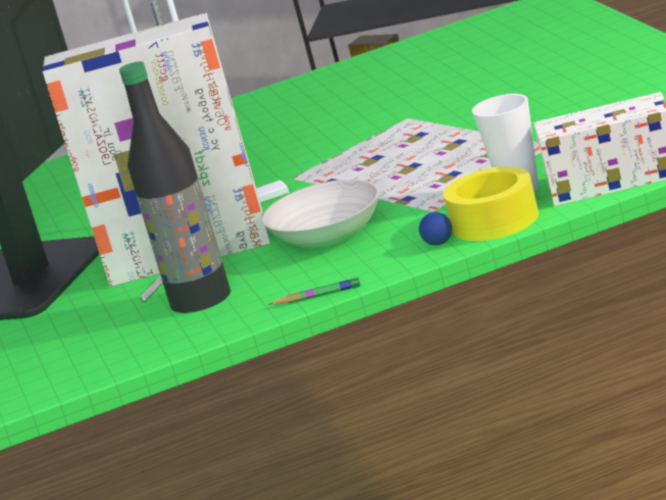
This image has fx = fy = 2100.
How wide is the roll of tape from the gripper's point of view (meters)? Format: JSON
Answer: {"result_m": 0.1}
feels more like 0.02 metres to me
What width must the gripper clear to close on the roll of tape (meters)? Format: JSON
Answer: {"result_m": 0.1}
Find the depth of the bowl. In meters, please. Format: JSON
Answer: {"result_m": 2.64}
